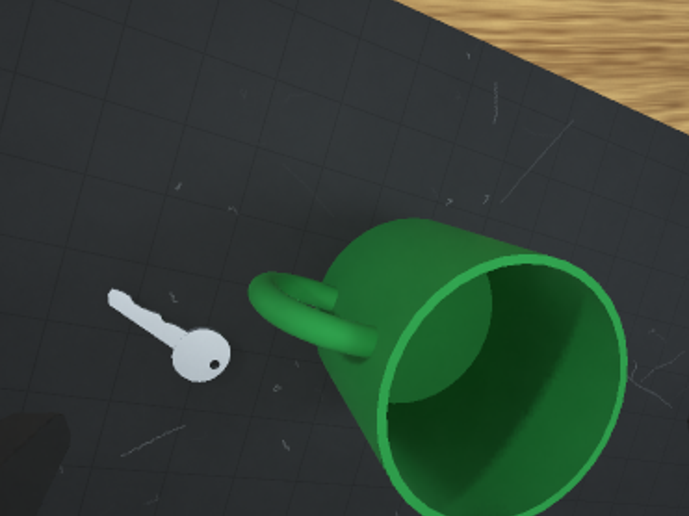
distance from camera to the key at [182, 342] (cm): 21.5
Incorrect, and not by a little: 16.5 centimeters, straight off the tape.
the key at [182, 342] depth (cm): 16.5
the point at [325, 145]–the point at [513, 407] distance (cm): 10.4
